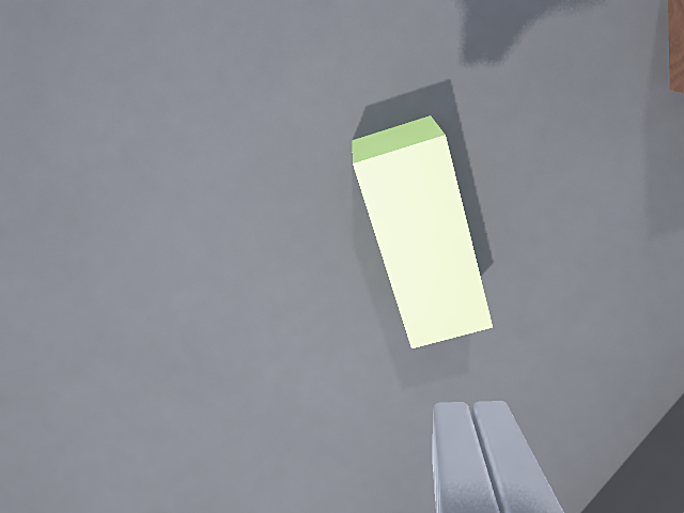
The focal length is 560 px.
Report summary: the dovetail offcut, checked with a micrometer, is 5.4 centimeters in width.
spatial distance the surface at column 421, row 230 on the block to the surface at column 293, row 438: 14.5 centimeters
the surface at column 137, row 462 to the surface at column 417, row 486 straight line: 14.9 centimeters
